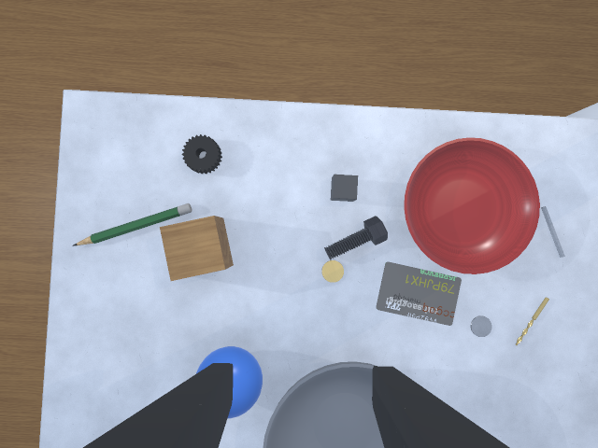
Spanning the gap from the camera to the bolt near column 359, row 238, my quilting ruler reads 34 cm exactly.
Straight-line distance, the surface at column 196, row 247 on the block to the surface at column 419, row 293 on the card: 20.1 cm.
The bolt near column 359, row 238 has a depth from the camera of 34 cm.
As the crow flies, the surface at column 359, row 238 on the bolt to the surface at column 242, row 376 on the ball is 14.8 cm.
